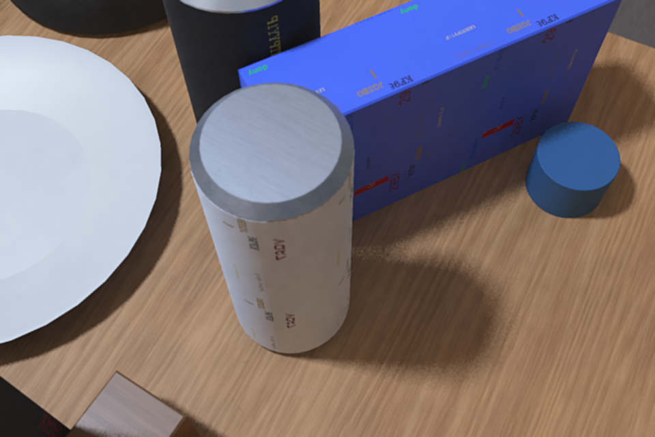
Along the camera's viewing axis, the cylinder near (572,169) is 362 mm out.
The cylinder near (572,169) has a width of 38 mm.
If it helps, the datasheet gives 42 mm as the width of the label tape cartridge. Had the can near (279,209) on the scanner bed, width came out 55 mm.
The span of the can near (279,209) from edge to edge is 55 mm.
